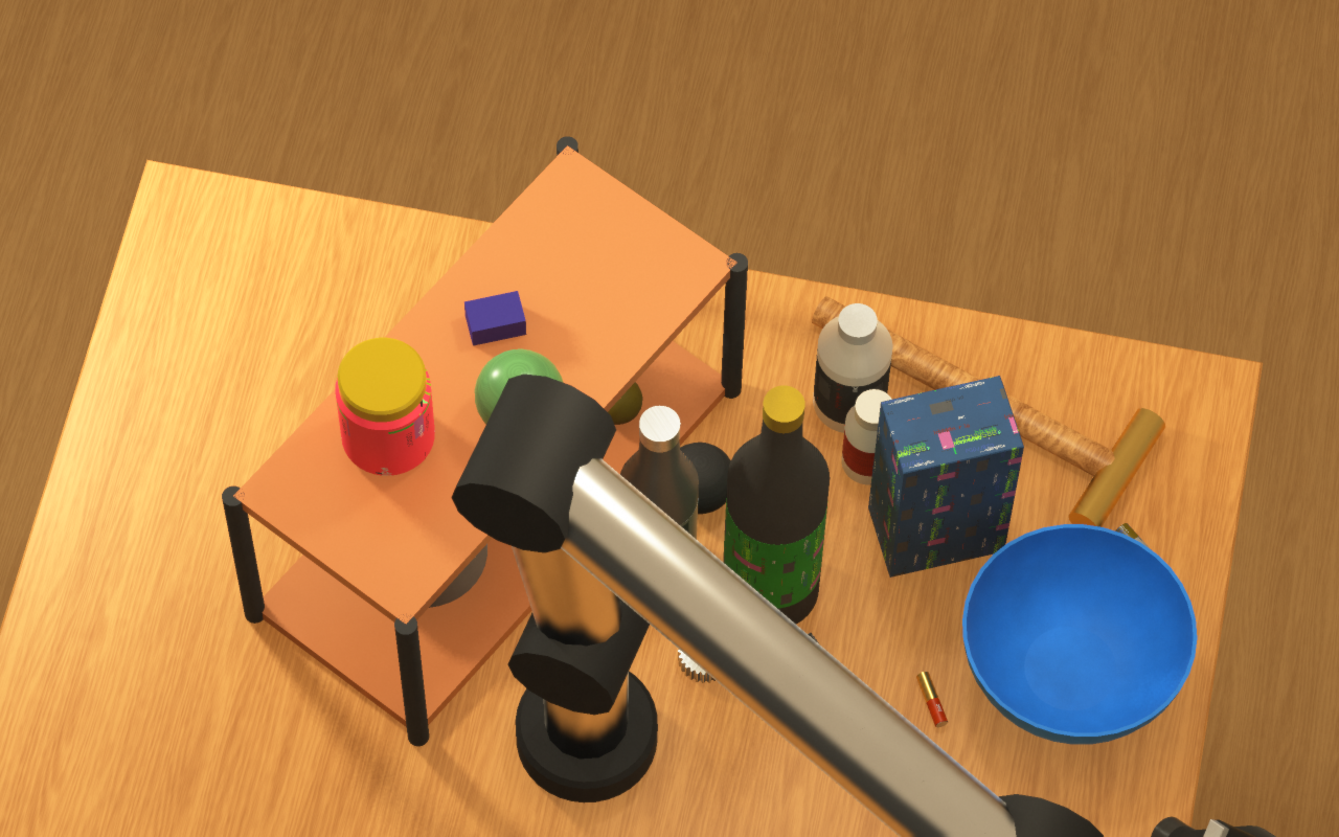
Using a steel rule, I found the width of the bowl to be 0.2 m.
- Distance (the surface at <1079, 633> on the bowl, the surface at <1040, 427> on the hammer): 0.2 m
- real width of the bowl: 0.2 m
